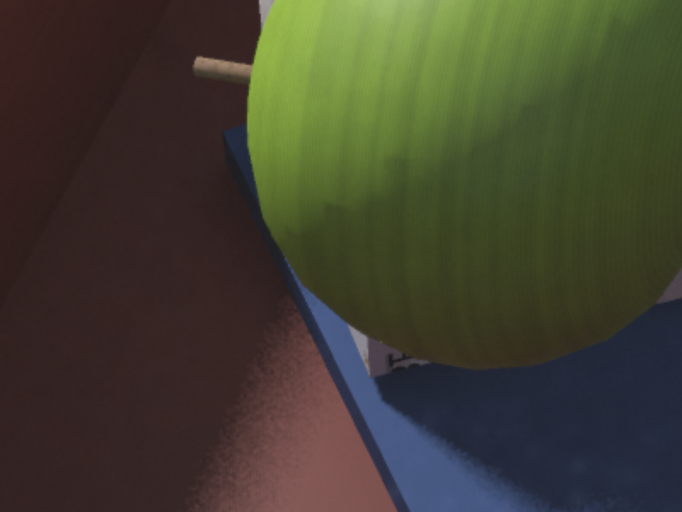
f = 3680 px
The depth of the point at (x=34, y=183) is 54.5 cm.
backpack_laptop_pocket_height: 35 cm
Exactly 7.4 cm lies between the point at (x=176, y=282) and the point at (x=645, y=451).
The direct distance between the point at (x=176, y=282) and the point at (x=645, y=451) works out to 7.4 cm.
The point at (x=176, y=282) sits 51 cm from the camera.
